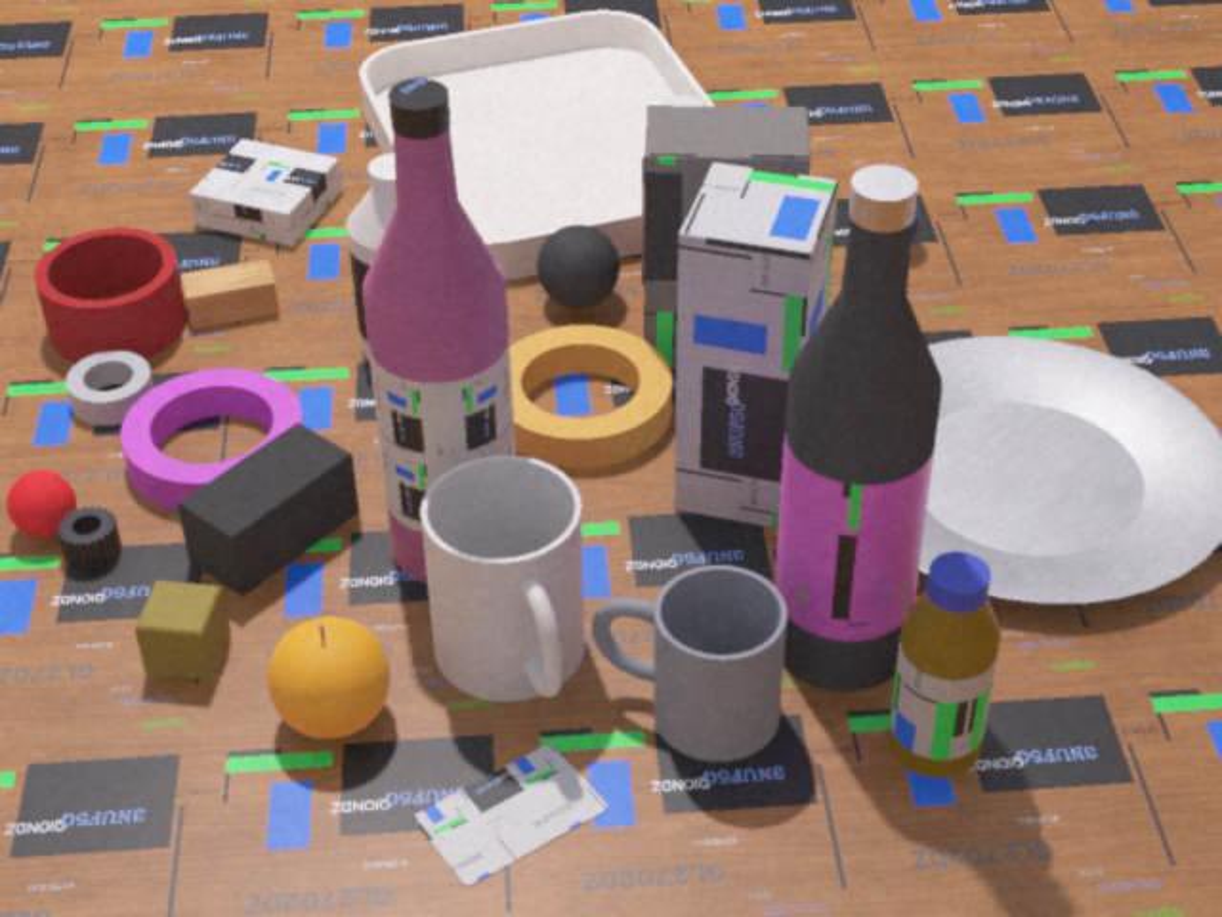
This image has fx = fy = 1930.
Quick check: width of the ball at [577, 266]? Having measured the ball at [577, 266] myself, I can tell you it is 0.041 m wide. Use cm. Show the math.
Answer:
True span ~ 4.1 cm (your figure)
So the width is 4.1 cm.
